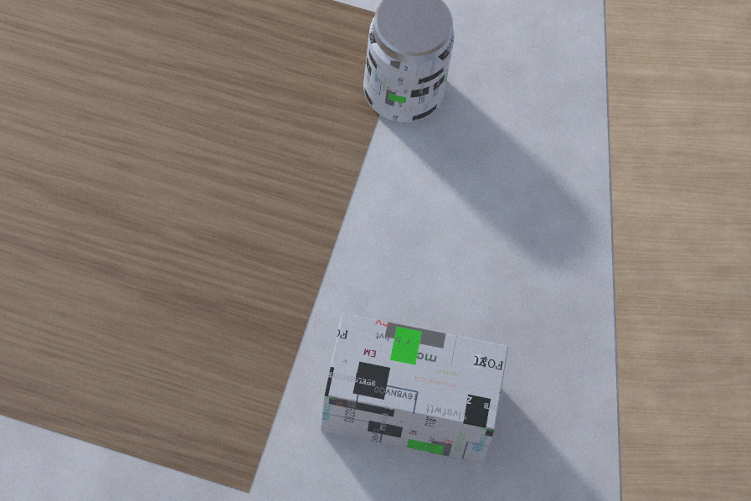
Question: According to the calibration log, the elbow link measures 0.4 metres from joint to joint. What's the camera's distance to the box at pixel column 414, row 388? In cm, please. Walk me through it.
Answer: True size: about 12.1 cm
Endpoints: (330, 371), (498, 405)
Size in the image = sqrt((498 - 330)^2 + (405 - 371)^2) = 171 px
Focal length: about 1950 px
Depth = focal length * true size / size in the image = 1950 * 12.1 / 171 = 138.0 cm
